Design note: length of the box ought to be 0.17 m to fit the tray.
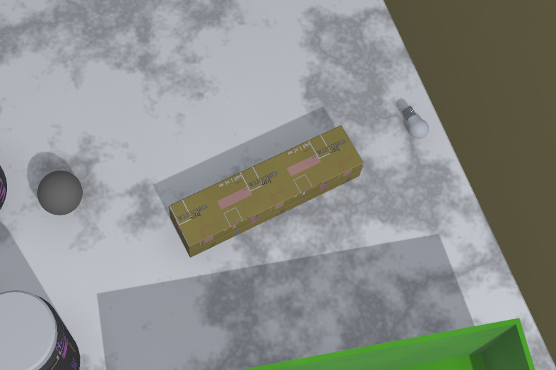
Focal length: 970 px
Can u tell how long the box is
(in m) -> Approximately 0.19 m.
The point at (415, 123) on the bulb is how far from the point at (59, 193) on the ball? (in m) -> Approximately 0.36 m.
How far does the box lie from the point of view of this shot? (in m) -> Approximately 0.92 m.
